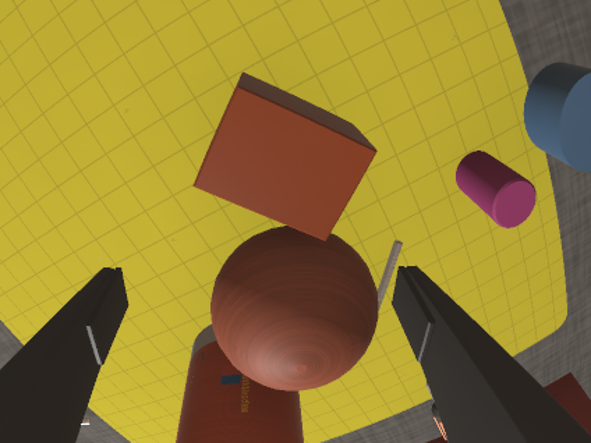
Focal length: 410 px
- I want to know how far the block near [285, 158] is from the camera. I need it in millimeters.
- 129 millimeters.
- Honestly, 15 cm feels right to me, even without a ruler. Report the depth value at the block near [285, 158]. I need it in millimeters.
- 129 millimeters.
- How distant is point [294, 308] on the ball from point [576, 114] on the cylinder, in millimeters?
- 138 millimeters.
